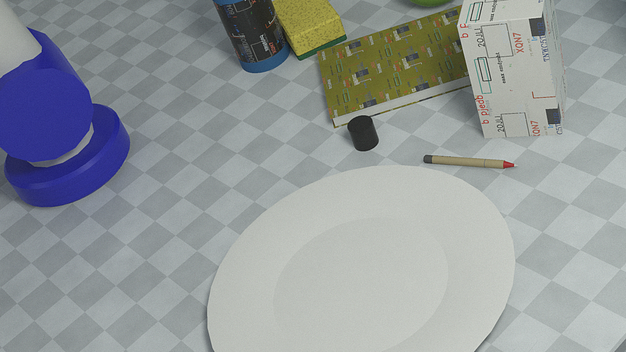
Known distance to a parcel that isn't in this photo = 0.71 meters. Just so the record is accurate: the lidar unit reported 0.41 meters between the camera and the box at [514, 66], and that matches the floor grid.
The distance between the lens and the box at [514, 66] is 0.41 meters.
